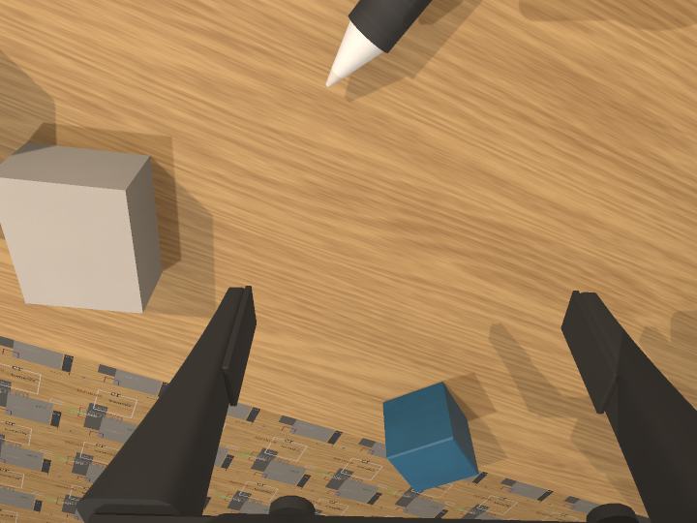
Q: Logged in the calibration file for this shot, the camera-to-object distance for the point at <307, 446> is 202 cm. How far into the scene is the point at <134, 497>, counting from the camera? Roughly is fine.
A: 9 cm
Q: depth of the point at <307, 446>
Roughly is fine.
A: 202 cm
